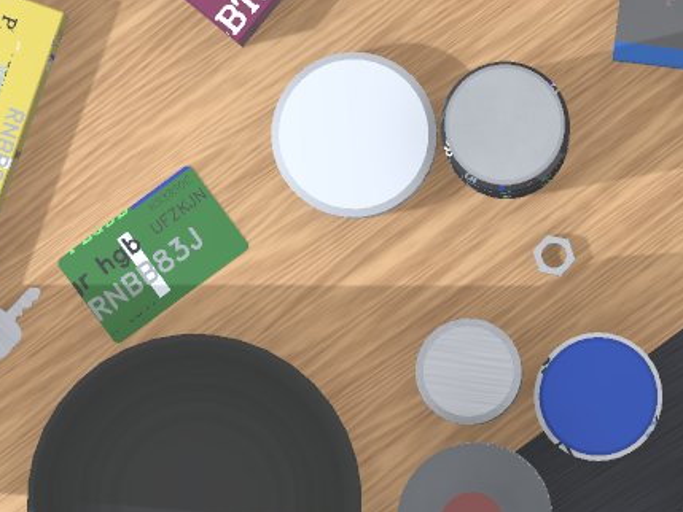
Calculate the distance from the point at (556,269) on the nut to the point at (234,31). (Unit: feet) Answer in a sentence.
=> The straight-line distance between the point at (556,269) on the nut and the point at (234,31) is 0.7 feet.
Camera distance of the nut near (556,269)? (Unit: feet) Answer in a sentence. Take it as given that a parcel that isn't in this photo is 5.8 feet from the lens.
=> The depth of the nut near (556,269) is 11.2 feet.
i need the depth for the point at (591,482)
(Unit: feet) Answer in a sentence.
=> Along the camera's viewing axis, the point at (591,482) is 11.2 feet out.
